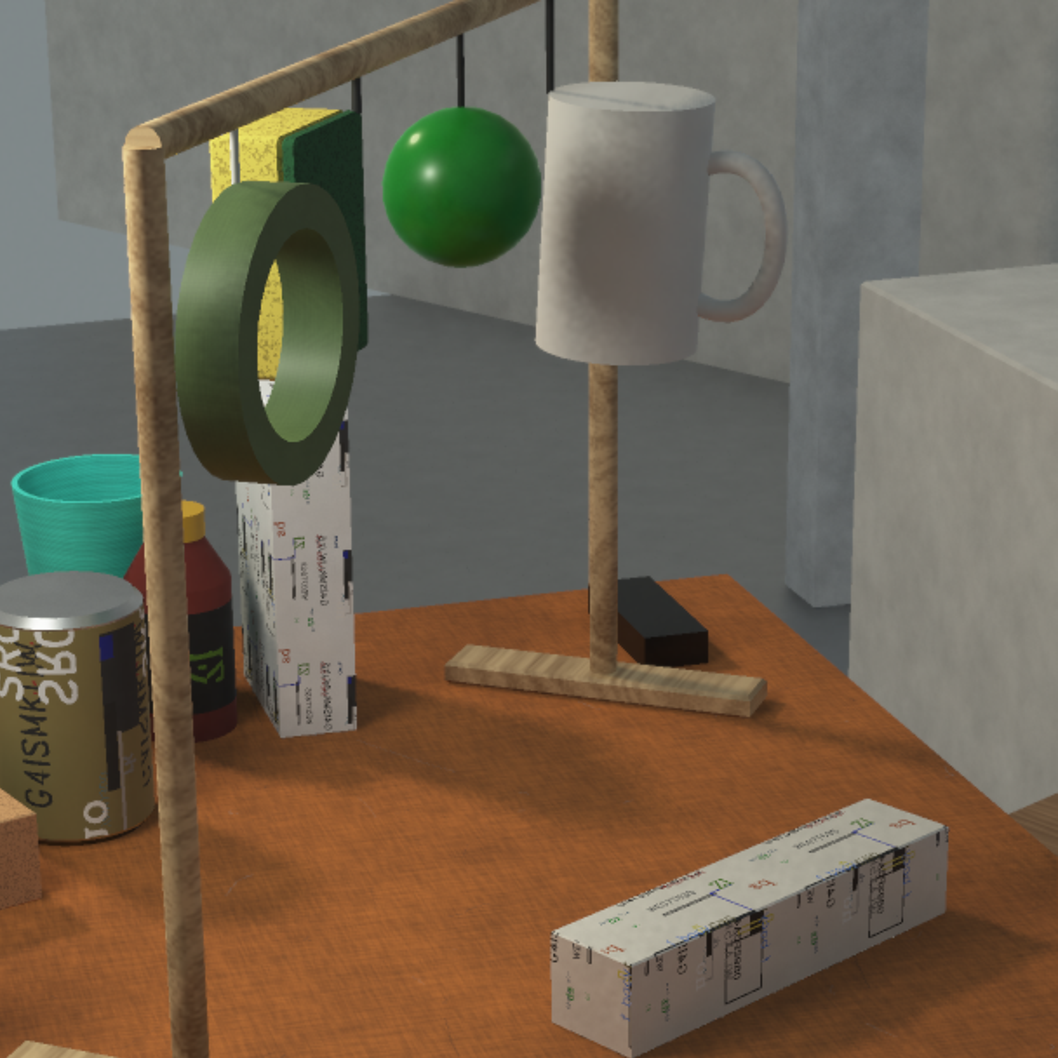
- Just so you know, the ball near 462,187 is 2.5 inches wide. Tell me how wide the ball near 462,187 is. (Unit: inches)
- 2.5 inches
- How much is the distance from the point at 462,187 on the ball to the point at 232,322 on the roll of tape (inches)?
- 9.3 inches
